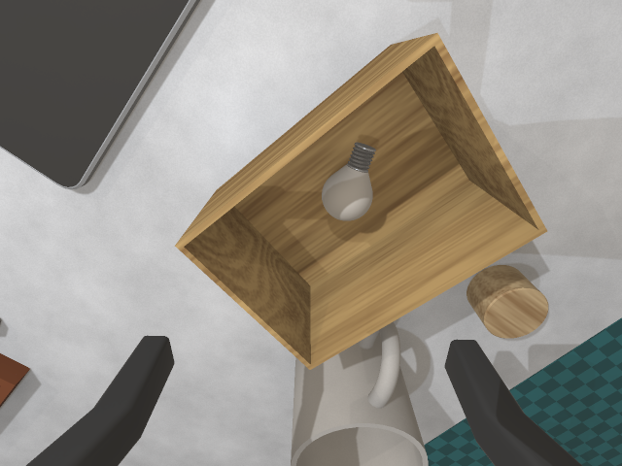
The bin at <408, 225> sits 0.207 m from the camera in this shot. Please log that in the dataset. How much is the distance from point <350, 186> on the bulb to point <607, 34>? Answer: roughly 0.146 m
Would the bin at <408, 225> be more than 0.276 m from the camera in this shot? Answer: nope
